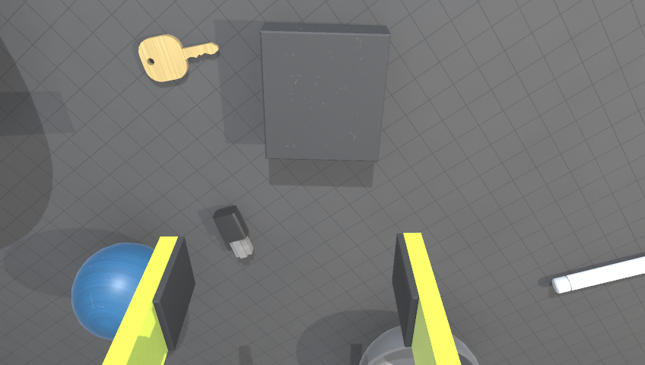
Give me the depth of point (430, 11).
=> 0.237 m
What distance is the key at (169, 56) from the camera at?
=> 0.247 m
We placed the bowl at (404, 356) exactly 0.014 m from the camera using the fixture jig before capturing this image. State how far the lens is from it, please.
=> It looks closer to 0.371 m, so I'd double-check that 0.014 m.
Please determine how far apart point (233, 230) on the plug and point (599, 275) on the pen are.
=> 0.259 m
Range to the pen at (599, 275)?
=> 0.317 m
